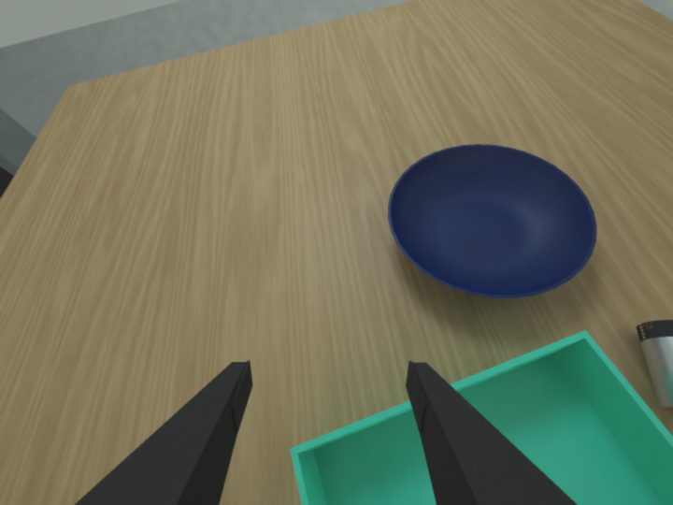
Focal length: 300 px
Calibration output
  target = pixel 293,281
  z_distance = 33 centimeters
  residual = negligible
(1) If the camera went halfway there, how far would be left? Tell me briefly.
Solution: Going by the figure you gave, it's 16.5 centimeters.
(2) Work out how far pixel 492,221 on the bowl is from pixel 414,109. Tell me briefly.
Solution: Straight line: 22.3 centimeters.
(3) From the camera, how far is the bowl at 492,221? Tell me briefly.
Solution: It's 32.6 centimeters away.
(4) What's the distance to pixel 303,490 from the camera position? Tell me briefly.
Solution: That's 19.2 centimeters.
